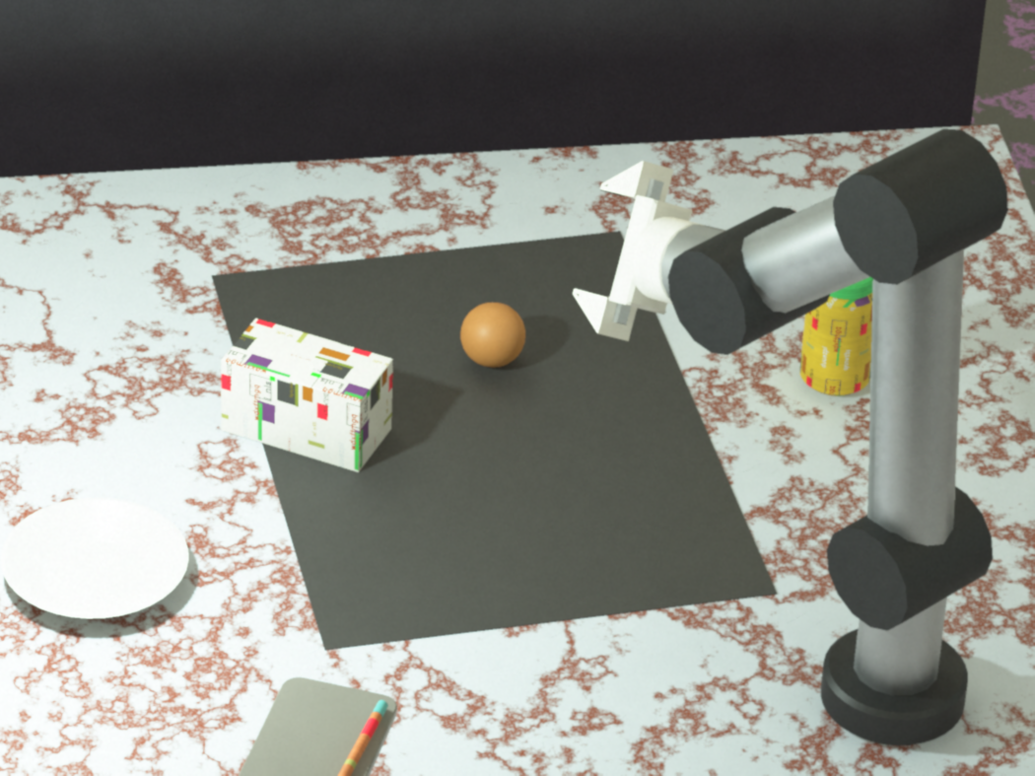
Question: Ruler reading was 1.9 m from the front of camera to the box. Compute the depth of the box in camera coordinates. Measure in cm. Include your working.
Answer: Distance: about 190.0 cm, as given
So the depth is 190.0 cm.
